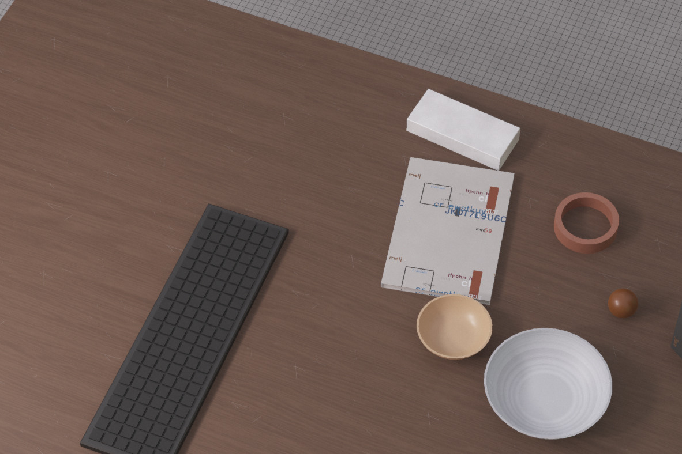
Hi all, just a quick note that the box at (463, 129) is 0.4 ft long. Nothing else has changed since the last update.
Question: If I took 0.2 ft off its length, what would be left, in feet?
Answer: 0.2 ft

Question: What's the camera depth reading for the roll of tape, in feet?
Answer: about 6.6 ft

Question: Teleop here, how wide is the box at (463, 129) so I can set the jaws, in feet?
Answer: about 0.2 ft

